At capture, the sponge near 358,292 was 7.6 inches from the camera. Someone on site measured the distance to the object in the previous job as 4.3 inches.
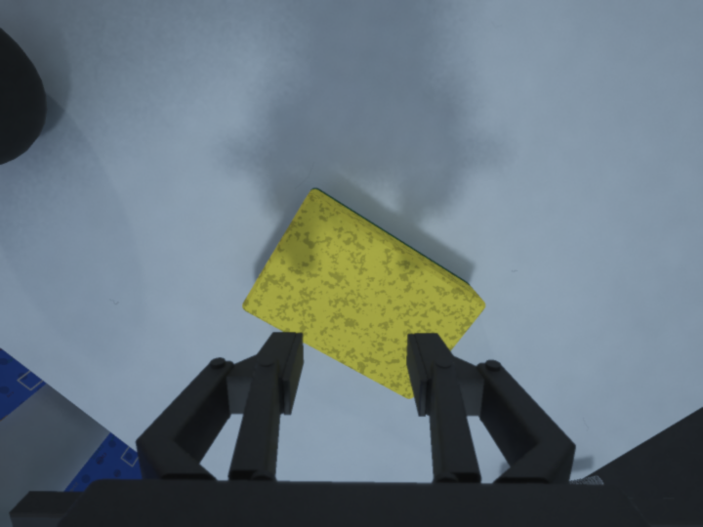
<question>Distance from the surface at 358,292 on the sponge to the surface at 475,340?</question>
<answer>A string stretched from the surface at 358,292 on the sponge to the surface at 475,340 would measure 3.5 inches.</answer>
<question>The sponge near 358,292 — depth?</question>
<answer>The distance between the lens and the sponge near 358,292 is 7.6 inches.</answer>
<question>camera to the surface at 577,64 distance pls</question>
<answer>The distance between the lens and the surface at 577,64 is 7.5 inches.</answer>
